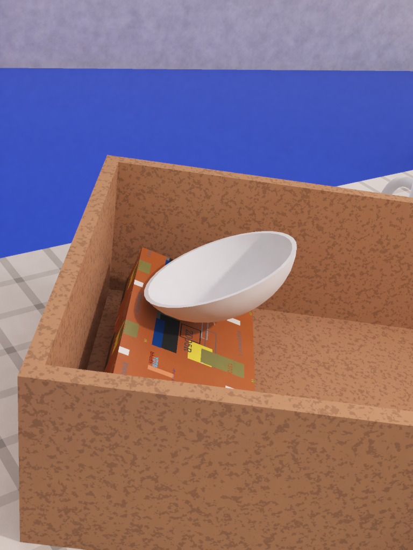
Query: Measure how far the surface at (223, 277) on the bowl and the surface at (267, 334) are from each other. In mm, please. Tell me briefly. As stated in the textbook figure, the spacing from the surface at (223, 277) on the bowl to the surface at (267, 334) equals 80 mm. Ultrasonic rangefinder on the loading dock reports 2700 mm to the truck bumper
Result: From what you told me, 80 mm.
